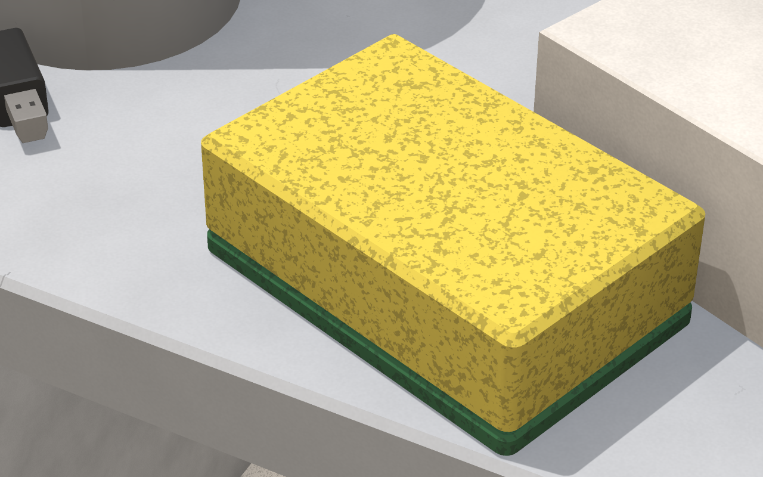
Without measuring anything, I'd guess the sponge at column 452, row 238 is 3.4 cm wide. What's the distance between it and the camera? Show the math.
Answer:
Actual size ≈ 6.9 cm
Edge pixels: (357, 355), (530, 110)
Size in the image = √((530 - 357)² + (355 - 110)²) = 300 px
Focal length ≈ 1950 px
Depth = focal length × actual size / size in the image = 1950 × 6.9 / 300 = 44.9 cm
